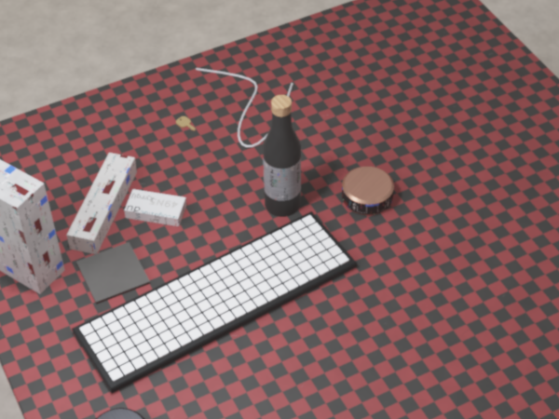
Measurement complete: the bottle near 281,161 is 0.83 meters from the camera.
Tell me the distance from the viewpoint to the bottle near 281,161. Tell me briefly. 0.83 meters from the camera.
